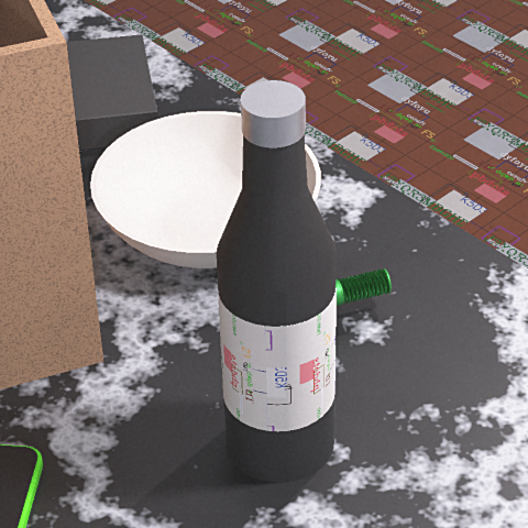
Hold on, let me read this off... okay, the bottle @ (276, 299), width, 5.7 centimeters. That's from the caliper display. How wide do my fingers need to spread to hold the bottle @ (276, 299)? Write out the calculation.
Actual size ≈ 5.7 cm (your figure)
There's nothing to calculate: the width is 5.7 cm.
